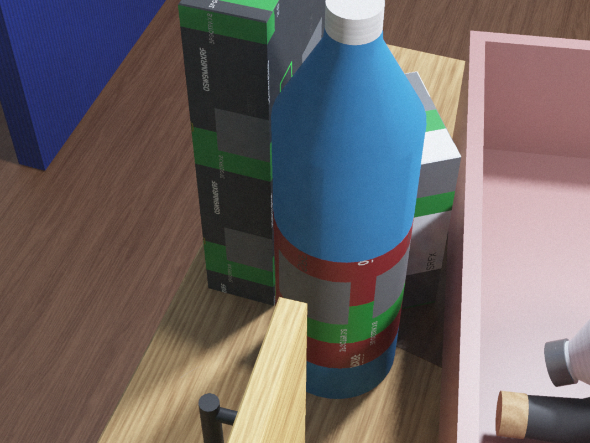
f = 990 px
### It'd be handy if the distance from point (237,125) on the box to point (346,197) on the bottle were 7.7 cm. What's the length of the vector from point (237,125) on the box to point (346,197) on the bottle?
11.4 cm

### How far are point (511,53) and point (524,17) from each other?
146.1 cm

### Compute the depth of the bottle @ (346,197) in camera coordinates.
54.8 cm

